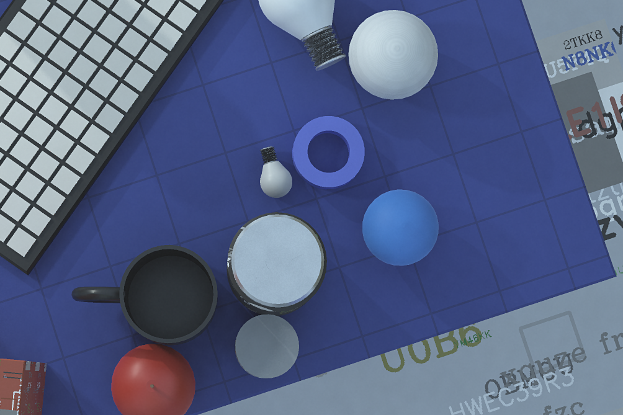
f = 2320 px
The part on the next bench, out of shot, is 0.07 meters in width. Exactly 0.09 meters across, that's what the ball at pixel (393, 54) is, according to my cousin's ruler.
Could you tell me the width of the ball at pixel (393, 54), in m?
0.09 meters, as you mentioned.
